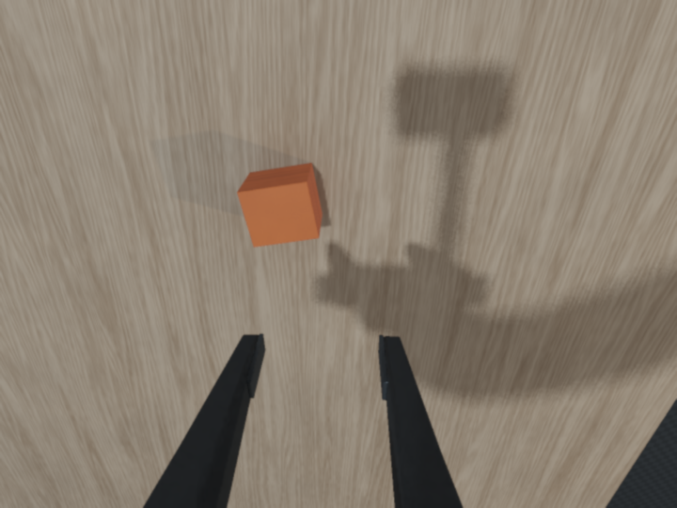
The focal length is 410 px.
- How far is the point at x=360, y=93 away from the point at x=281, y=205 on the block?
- 0.084 m
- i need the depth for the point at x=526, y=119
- 0.254 m
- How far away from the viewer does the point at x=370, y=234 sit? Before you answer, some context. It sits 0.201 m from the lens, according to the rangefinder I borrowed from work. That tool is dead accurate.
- 0.201 m
